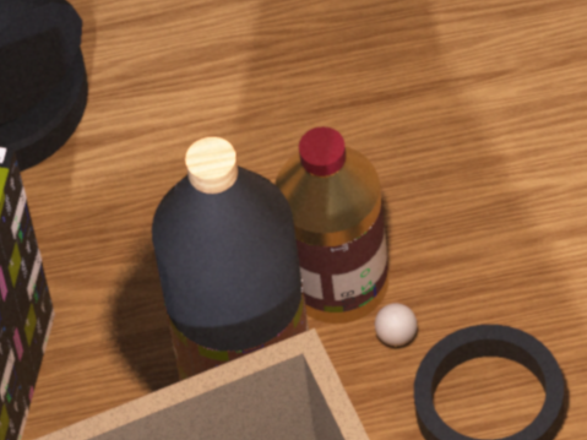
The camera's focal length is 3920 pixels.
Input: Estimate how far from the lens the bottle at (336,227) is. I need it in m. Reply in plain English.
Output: Estimated at 2.55 m.
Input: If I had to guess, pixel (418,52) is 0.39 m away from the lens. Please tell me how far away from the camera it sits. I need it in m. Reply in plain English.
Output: It's 2.76 m away.
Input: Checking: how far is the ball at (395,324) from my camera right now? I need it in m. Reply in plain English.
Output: Maybe 2.61 m.
